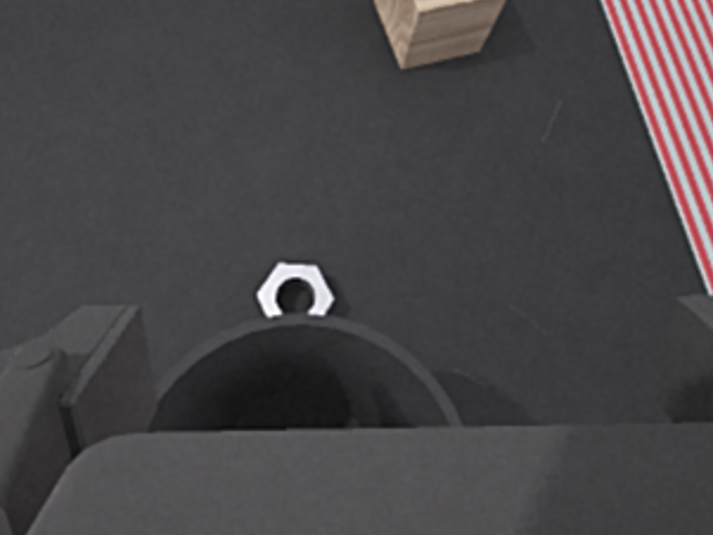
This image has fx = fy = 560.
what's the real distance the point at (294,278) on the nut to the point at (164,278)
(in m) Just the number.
0.055
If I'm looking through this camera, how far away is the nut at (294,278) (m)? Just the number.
0.224
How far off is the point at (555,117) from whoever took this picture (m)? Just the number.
0.268
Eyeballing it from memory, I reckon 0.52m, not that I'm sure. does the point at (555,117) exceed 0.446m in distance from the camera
no
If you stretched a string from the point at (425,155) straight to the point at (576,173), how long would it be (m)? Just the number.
0.072
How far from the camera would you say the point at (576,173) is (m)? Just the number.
0.261
